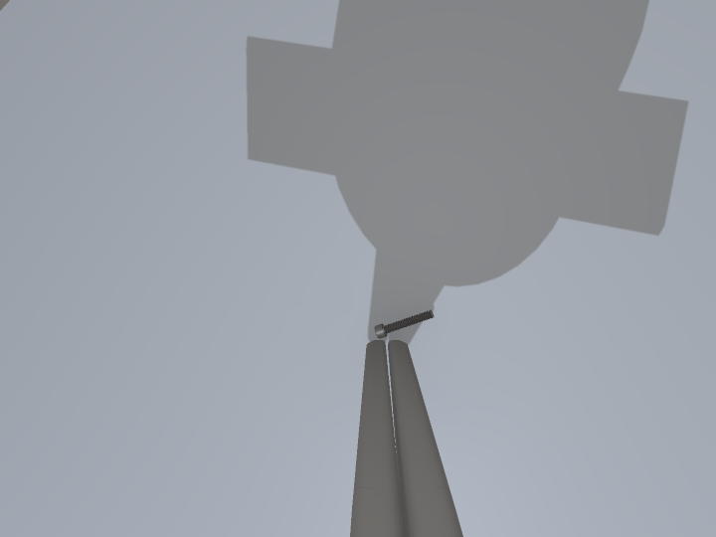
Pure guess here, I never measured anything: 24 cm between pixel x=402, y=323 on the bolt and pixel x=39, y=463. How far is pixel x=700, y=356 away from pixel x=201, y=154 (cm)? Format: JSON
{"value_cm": 17.3}

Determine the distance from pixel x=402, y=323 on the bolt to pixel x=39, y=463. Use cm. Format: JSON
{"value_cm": 17.3}

